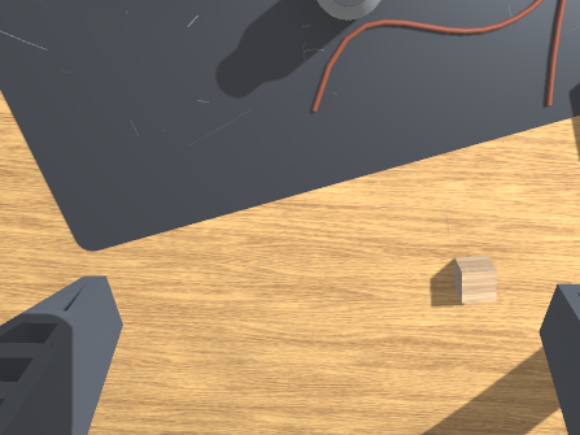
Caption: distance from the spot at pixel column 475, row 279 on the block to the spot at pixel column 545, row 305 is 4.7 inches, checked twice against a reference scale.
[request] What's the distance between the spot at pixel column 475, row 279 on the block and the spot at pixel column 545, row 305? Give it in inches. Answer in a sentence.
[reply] The stated value is 4.7 inches.
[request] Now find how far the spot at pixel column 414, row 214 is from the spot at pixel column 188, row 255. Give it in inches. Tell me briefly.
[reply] Straight line: 10.5 inches.
